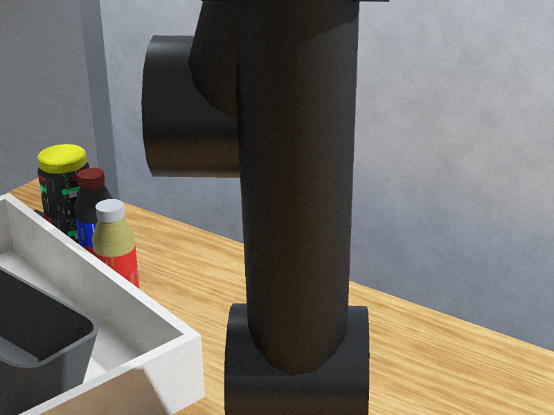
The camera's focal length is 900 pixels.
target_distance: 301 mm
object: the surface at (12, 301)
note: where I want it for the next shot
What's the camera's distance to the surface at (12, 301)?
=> The depth is 920 mm.
